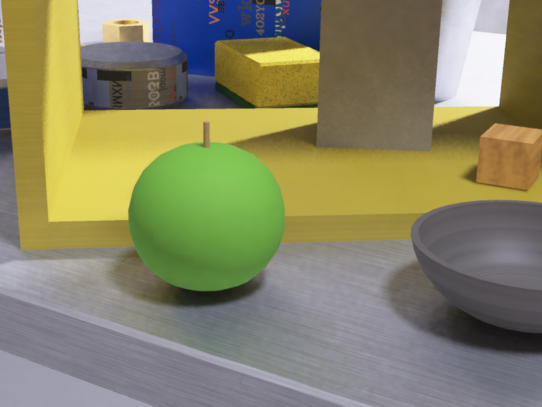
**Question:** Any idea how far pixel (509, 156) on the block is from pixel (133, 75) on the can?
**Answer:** 27.7 centimetres

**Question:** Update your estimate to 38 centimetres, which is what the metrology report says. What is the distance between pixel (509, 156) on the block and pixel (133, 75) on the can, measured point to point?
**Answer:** 38 centimetres

